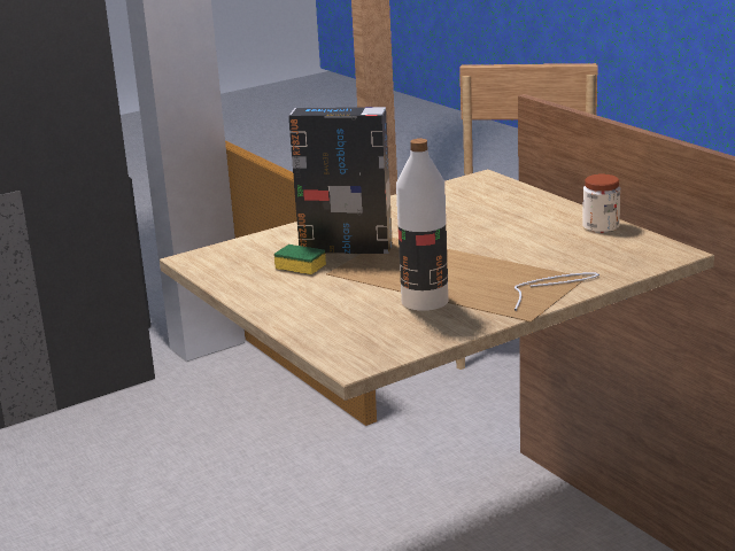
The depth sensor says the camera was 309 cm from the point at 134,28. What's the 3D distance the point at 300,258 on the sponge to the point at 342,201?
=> Straight line: 13 cm.
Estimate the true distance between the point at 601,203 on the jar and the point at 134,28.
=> Straight line: 141 cm.
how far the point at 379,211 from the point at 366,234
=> 5 cm
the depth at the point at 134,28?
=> The depth is 309 cm.
